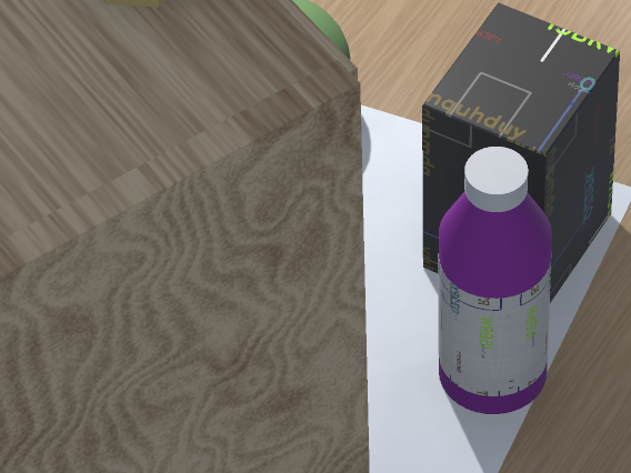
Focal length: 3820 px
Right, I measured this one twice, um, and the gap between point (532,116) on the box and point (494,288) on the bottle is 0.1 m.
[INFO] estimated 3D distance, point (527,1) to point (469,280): 0.32 m.
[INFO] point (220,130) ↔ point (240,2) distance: 0.06 m.
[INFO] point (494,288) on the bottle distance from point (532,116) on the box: 0.1 m.
